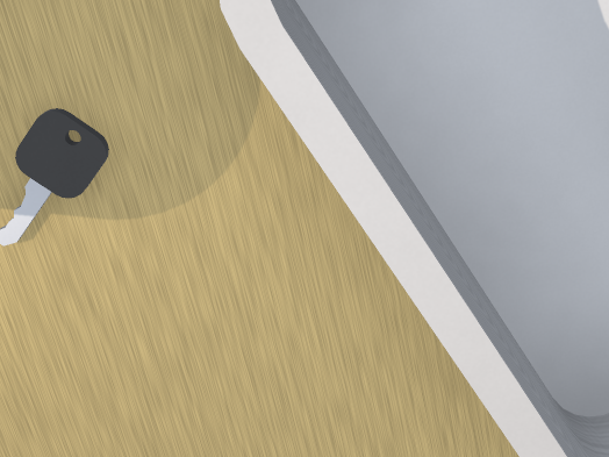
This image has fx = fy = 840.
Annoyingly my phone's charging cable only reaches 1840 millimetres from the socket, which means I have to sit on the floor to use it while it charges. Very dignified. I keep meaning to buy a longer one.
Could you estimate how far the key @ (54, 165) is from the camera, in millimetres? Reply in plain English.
222 millimetres from the camera.
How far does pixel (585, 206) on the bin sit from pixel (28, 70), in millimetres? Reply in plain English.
About 150 millimetres, straight-line.
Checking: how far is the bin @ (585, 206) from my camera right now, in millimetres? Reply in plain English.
226 millimetres, roughly.
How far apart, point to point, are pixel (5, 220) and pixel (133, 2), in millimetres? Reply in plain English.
The distance is about 68 millimetres.
